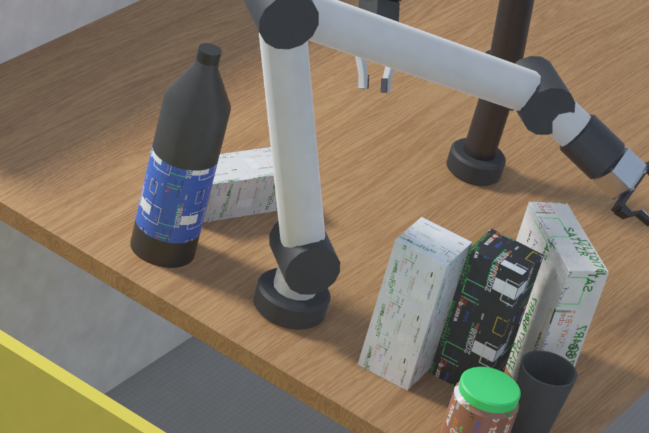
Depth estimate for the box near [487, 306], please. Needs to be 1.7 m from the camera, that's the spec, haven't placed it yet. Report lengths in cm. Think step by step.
Real span ~ 9.4 cm
Opposite edges: (452, 300), (520, 323)
Span in the image = sqrt((520 - 452)**2 + (323 - 300)**2) = 72 px
Focal length ~ 2430 px
Distance from the camera = focal length * real span / span in the image = 2430 * 9.4 / 72 = 317.2 cm
